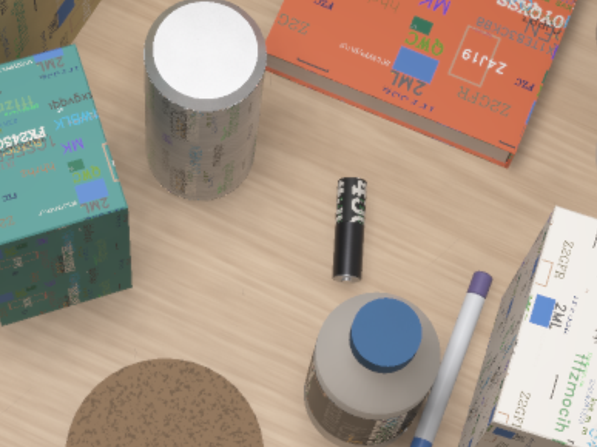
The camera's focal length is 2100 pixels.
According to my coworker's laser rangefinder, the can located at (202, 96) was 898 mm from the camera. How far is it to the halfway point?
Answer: 449 mm
